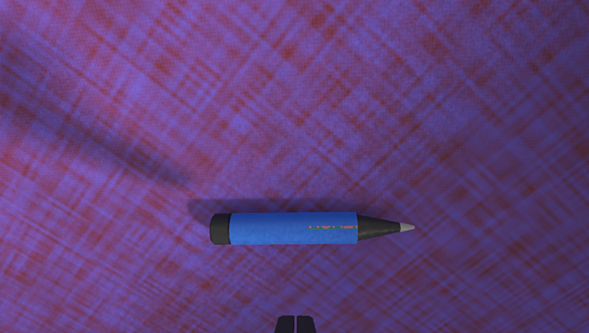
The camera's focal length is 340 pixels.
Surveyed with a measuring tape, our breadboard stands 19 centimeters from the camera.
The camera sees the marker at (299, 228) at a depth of 15 centimeters.
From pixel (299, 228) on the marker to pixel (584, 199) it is 13 centimeters.
